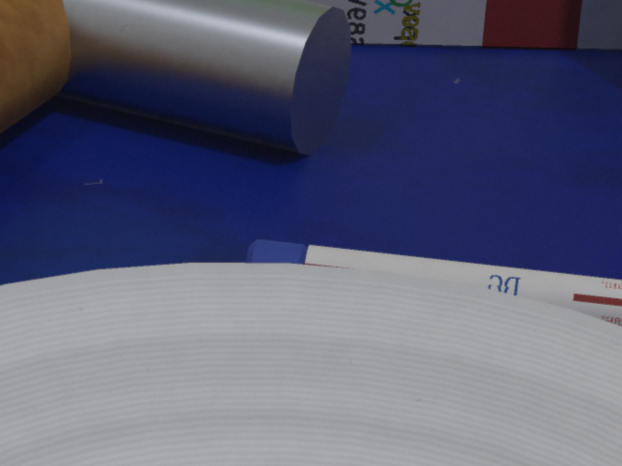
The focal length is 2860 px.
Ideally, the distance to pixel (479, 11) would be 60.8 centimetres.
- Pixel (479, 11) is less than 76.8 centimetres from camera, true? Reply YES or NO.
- YES
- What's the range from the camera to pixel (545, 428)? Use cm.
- 39.7 centimetres
